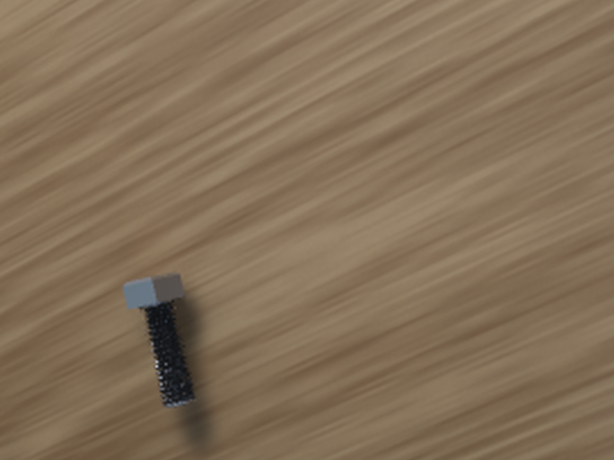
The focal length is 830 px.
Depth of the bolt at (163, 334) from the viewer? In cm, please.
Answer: 18.6 cm
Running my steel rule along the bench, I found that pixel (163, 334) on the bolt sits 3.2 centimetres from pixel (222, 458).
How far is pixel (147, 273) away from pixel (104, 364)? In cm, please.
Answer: 2.4 cm
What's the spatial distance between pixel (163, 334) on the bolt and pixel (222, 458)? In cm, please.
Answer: 3.2 cm
